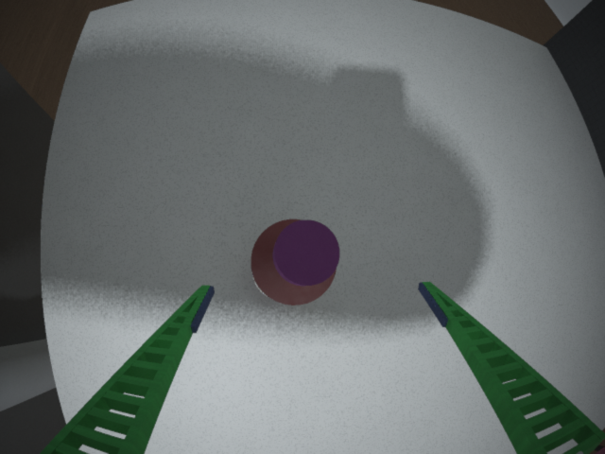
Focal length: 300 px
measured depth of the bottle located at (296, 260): 133 millimeters
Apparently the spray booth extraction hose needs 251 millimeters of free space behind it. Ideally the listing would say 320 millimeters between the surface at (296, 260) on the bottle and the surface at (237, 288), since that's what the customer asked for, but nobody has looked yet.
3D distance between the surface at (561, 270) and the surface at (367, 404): 361 millimeters
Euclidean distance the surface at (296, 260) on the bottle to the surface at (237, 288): 153 millimeters
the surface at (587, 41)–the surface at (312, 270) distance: 820 millimeters
